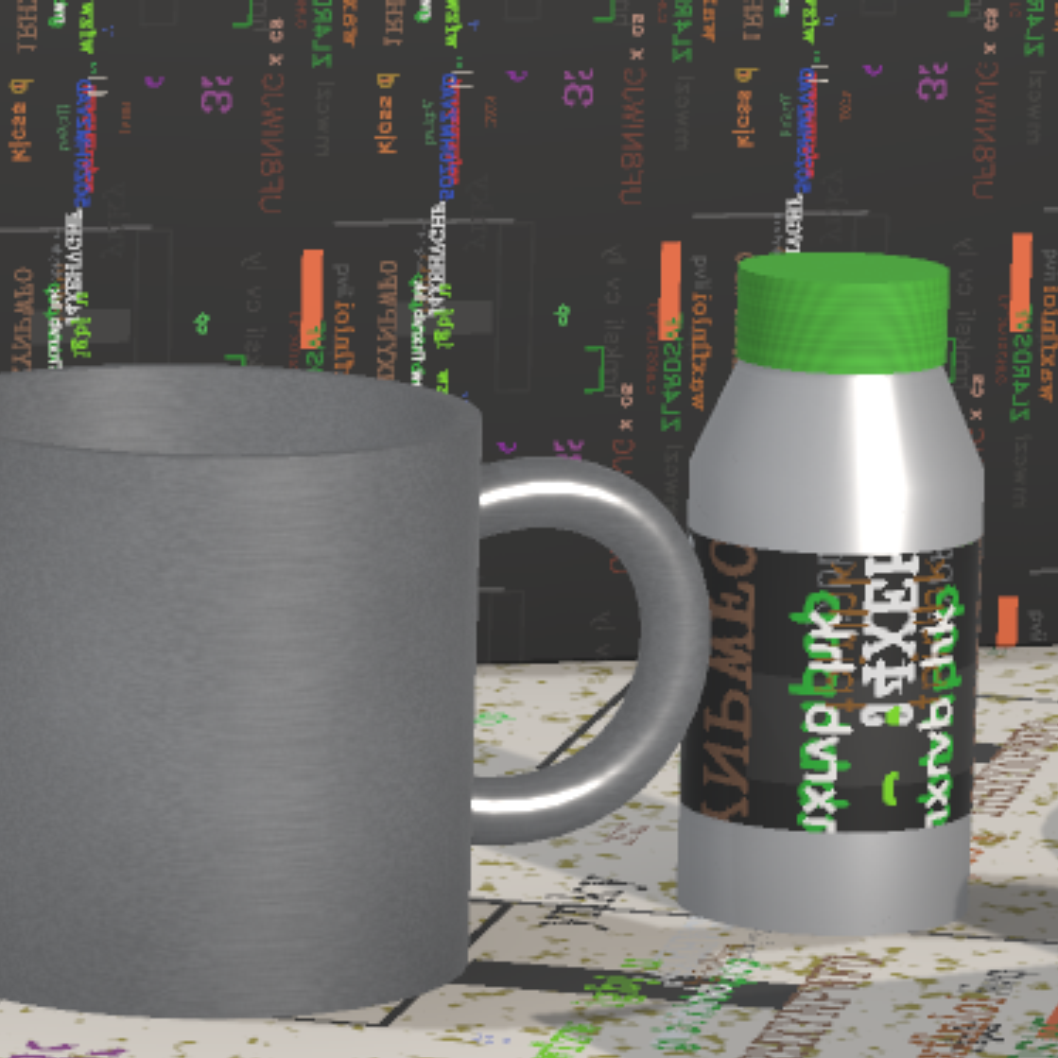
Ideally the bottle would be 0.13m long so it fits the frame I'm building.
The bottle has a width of 0.04m.
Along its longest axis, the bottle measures 0.1m.
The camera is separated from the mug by 1.16m.
